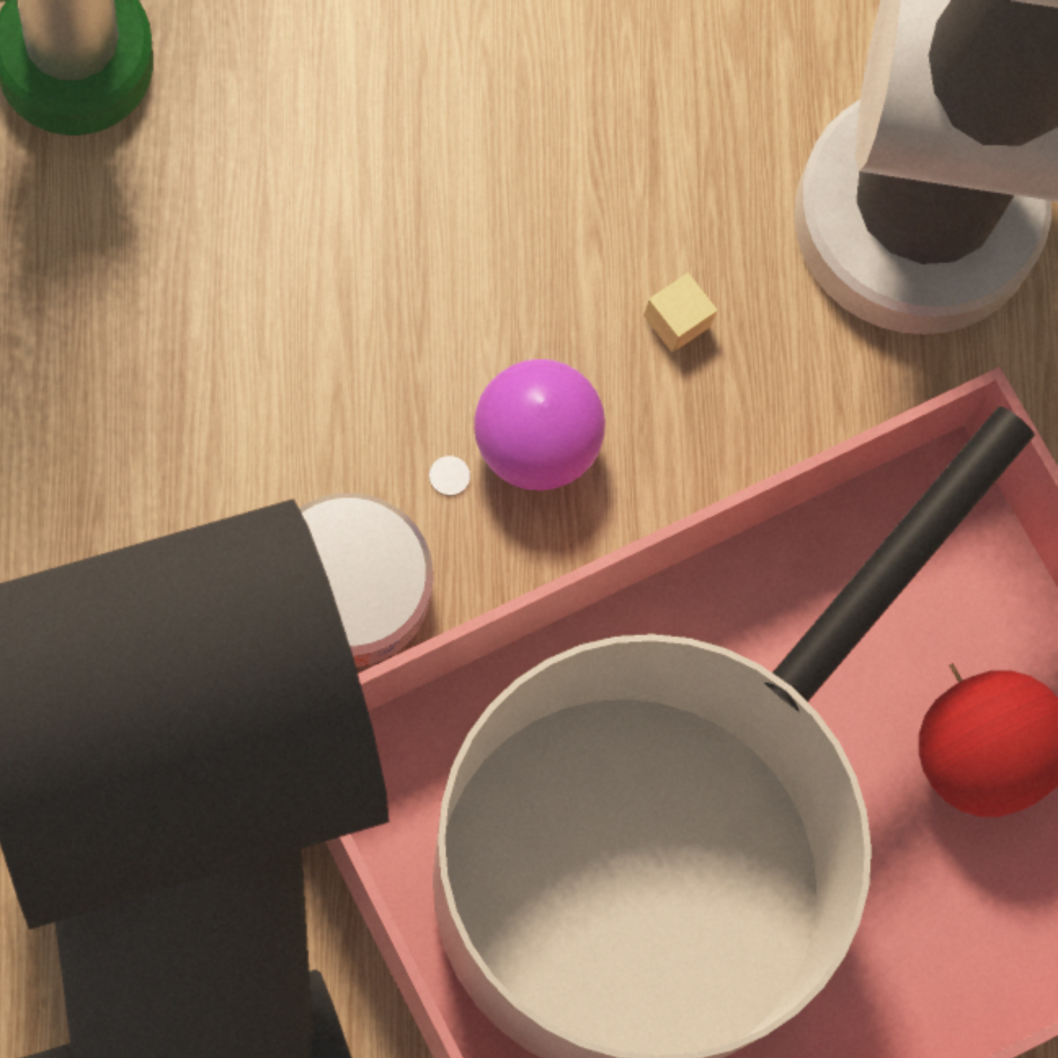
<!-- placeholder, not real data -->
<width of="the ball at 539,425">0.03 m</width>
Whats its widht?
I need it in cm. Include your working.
Depth ≈ 152.0 cm
Endpoints: (474, 424), (604, 424)
Size in the image = 604 - 474 = 130 px
Focal length ≈ 3020 px
Real size = depth * size in the image / focal length = 152.0 * 130 / 3020 = 6.5 cm
